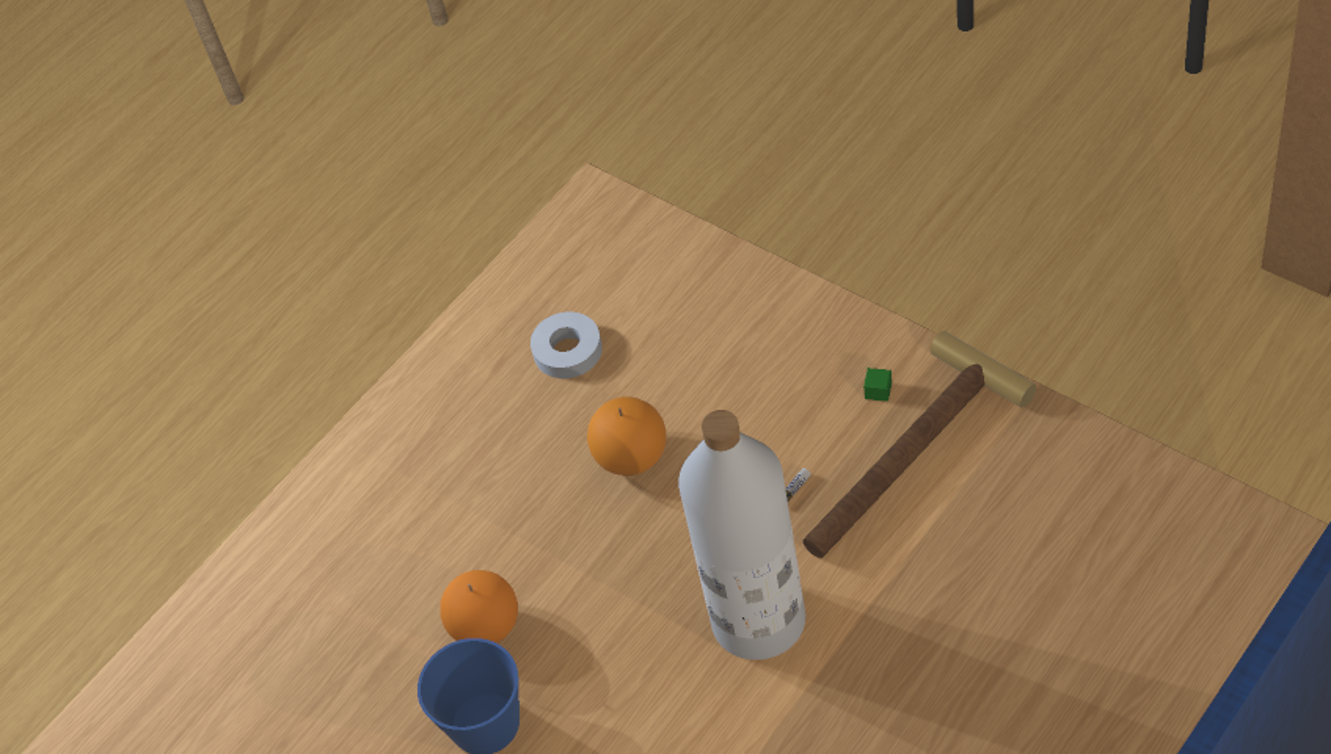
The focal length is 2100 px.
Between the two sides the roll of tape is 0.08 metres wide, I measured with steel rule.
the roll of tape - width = 0.08 metres
